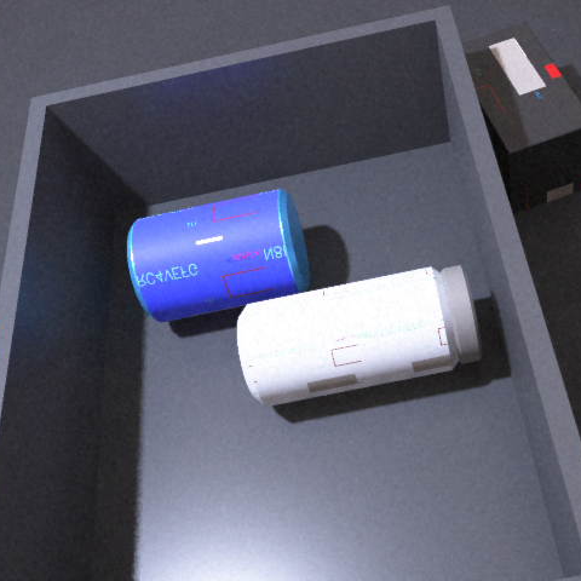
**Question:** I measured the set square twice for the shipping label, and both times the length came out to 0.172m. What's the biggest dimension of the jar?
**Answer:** 0.144m.

